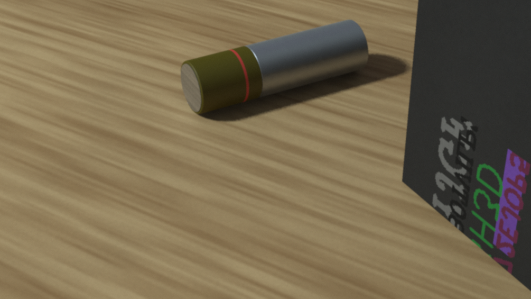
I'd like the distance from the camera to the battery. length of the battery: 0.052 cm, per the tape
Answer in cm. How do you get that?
0.052 cm can't be right, so I'll go by the picture.
True size ≈ 5.2 cm
Endpoints: (182, 90), (366, 39)
Size in pixels = sqrt((366 - 182)^2 + (90 - 39)^2) = 191 px
Focal length ≈ 930 px
Distance from the camera = focal length * true size / size in pixels = 930 * 5.2 / 191 = 25.3 cm
